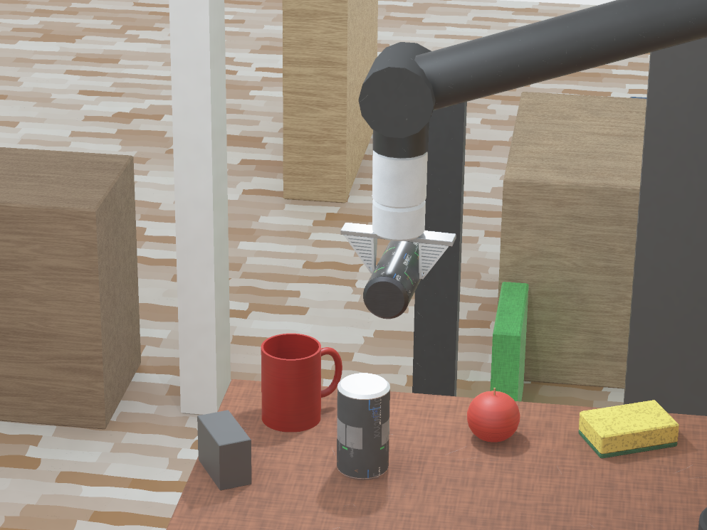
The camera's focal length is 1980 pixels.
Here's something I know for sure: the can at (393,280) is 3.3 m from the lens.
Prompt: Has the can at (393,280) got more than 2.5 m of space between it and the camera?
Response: yes

